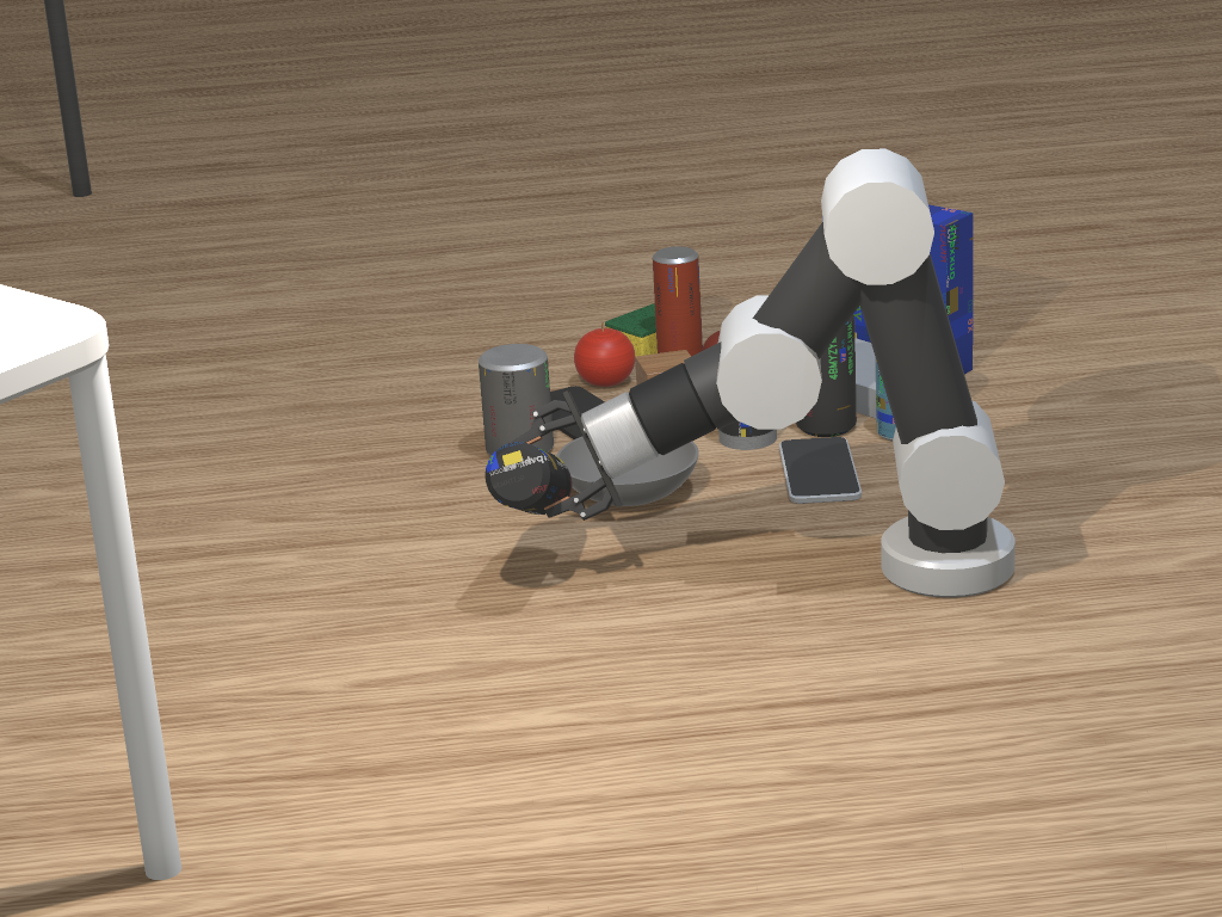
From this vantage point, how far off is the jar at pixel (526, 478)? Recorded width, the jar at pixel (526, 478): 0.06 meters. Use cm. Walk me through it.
Actual span ≈ 6.0 cm (your figure)
Endpoints: (518, 508), (538, 448)
Span in pixels = √((538 - 518)² + (508 - 448)²) = 63 px
Focal length ≈ 2430 px
Distance from the camera = focal length · actual span / span in pixels = 2430 · 6.0 / 63 = 231.4 cm
